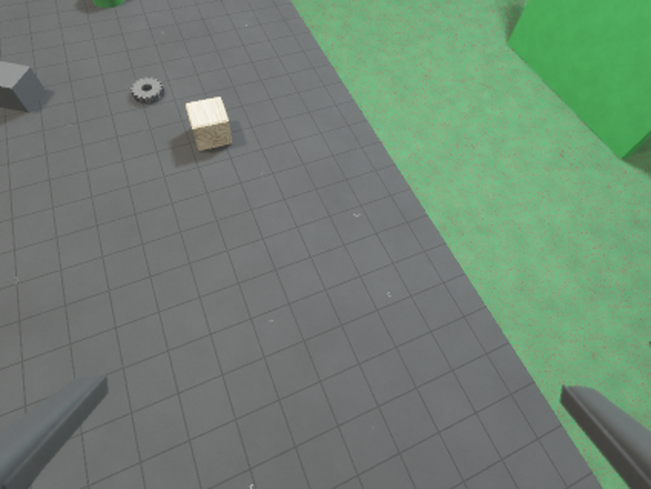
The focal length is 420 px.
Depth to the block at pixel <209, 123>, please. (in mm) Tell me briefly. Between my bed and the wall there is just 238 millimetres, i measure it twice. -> It's about 357 millimetres away.
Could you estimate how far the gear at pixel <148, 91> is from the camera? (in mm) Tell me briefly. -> The gear at pixel <148, 91> sits about 400 millimetres away.
